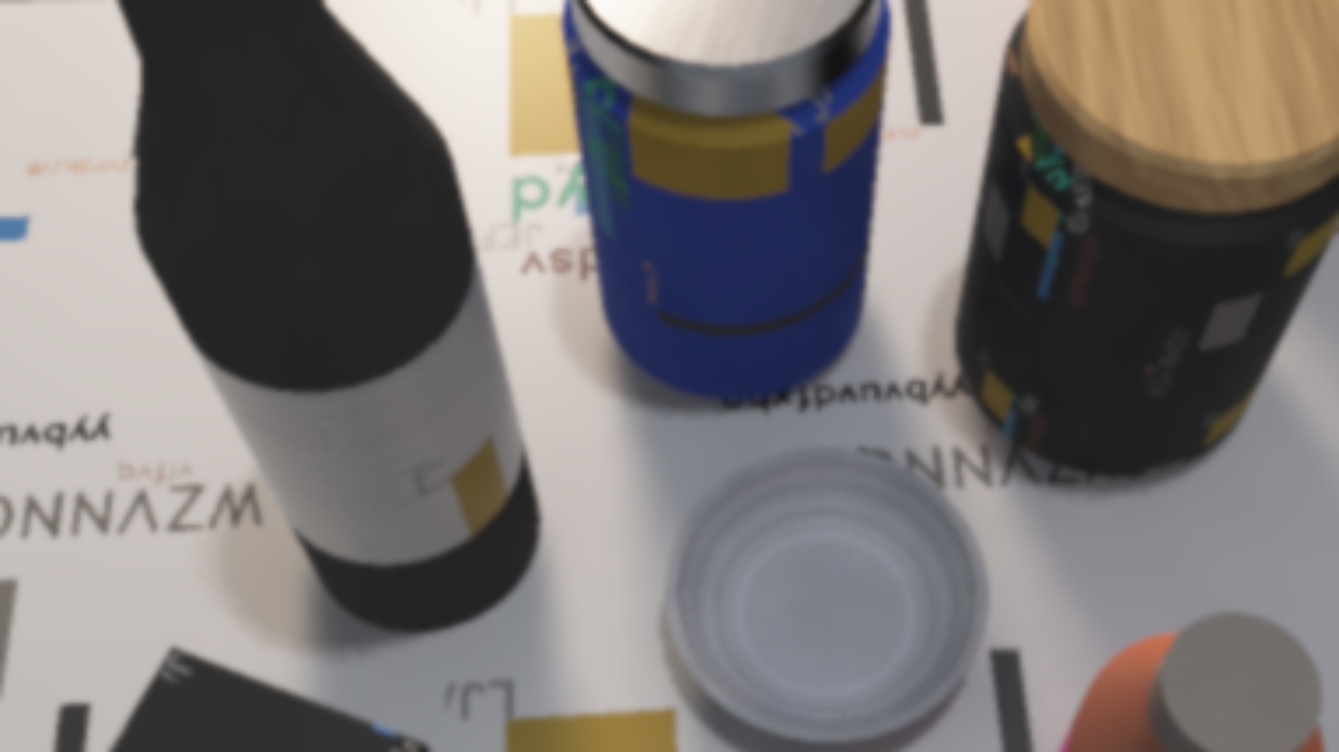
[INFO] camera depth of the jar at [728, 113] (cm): 35.6
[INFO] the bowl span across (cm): 8
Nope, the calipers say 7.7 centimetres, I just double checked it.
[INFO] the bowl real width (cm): 7.7
